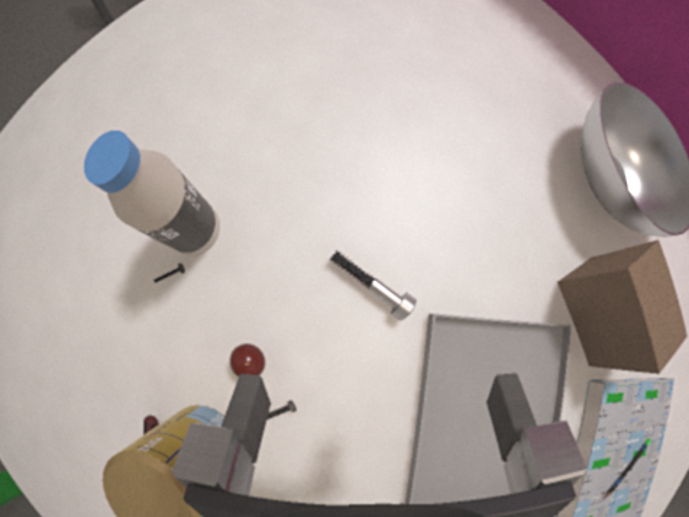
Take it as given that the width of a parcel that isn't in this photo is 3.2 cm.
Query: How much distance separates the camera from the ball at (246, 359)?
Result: 24.2 cm.
